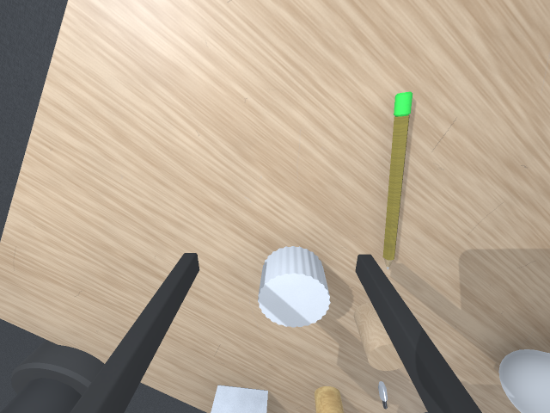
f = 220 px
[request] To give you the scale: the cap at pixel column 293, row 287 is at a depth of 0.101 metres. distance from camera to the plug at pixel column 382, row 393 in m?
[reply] 0.155 metres
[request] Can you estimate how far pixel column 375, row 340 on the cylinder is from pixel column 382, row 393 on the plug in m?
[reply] 0.083 metres
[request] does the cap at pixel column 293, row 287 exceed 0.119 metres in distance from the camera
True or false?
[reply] false
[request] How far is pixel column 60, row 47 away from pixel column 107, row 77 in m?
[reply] 0.019 metres
